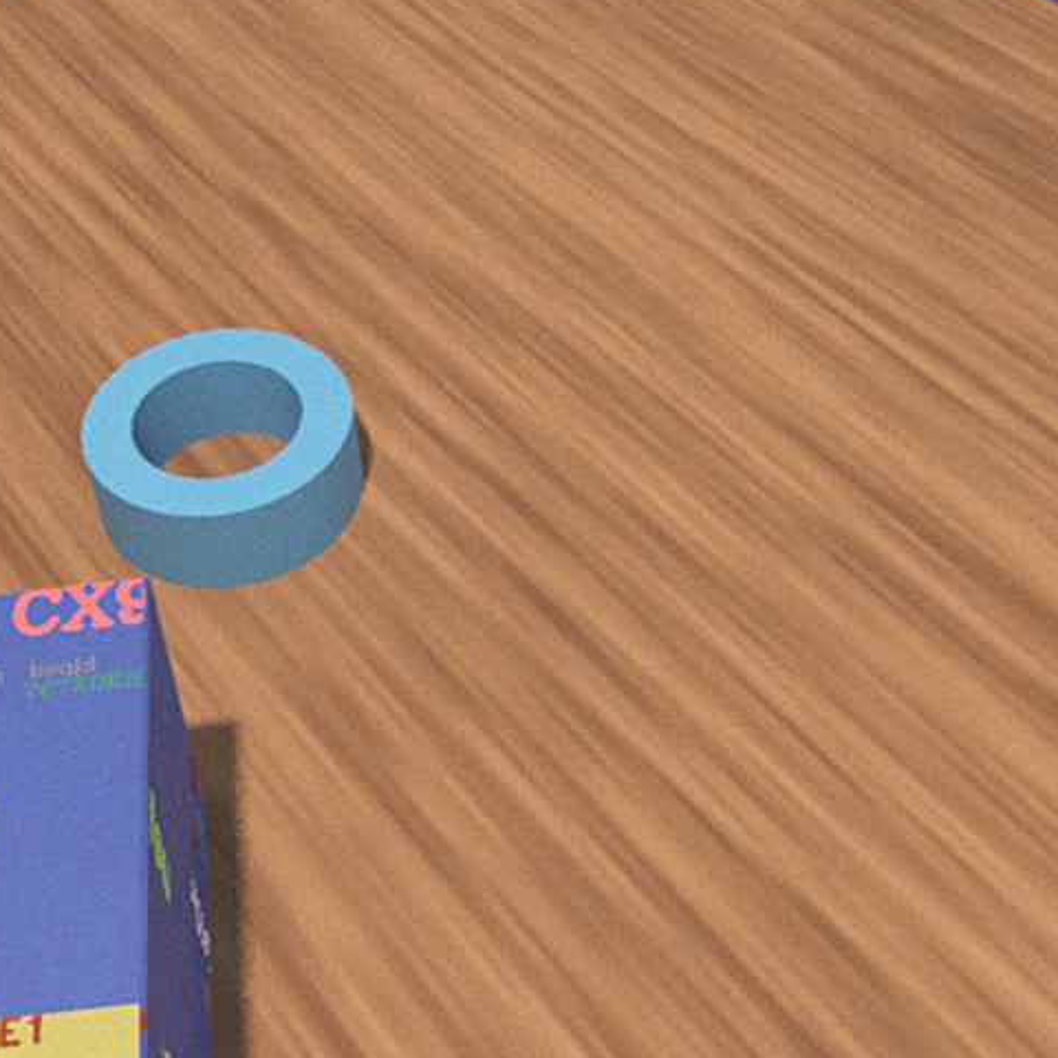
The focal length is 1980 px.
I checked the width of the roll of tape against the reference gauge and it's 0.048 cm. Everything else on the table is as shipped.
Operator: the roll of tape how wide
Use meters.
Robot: About 0.048 m, going by the photo. Is 0.048 cm a typo?
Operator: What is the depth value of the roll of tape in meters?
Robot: 0.347 m.
